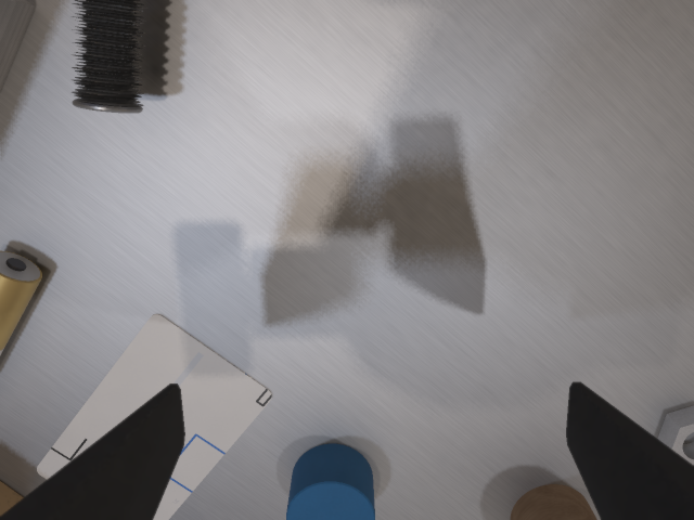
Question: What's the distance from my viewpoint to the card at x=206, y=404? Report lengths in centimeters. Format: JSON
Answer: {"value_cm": 23.7}

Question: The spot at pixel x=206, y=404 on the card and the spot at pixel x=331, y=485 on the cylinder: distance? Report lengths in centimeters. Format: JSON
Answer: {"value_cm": 5.6}

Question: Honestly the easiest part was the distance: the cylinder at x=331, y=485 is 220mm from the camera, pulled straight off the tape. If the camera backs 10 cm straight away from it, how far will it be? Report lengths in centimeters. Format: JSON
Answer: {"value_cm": 32}

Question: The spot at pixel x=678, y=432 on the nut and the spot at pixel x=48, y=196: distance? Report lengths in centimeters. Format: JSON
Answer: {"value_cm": 23.9}

